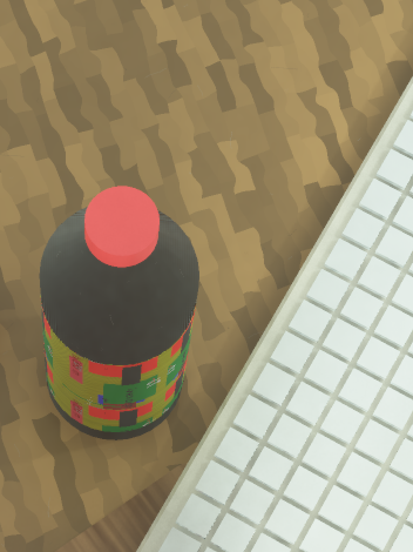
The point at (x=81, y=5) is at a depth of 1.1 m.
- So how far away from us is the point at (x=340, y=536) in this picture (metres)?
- 0.981 m
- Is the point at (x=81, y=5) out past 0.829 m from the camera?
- yes
